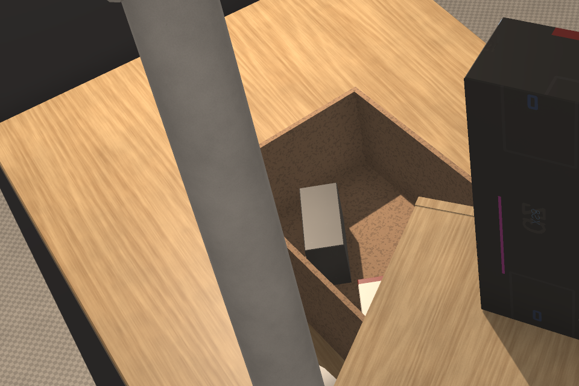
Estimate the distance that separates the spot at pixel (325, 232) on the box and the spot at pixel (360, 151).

Roughly 0.17 meters in a straight line.

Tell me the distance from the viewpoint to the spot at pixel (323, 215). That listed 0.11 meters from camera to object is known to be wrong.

The depth is 1.29 meters.

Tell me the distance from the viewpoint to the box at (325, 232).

Looks like 1.27 meters.

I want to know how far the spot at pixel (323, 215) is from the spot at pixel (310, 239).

Roughly 0.04 meters in a straight line.

